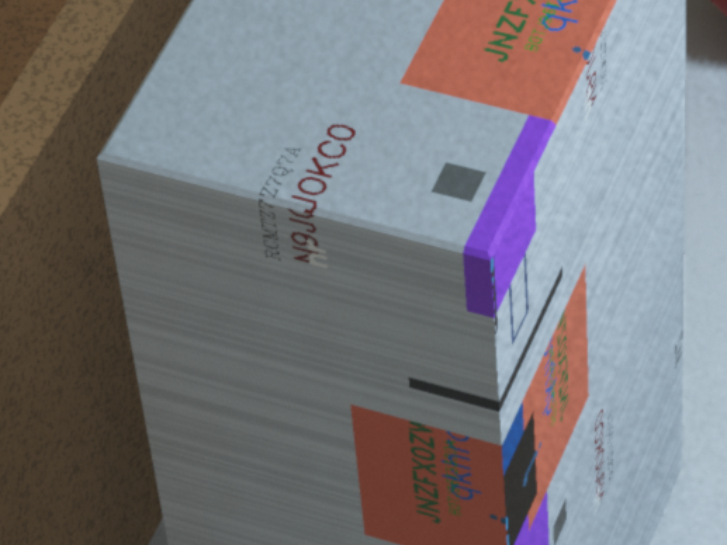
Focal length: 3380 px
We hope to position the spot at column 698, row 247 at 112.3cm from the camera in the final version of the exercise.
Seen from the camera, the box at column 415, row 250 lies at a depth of 47.7cm.
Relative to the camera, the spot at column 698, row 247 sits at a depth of 68cm.
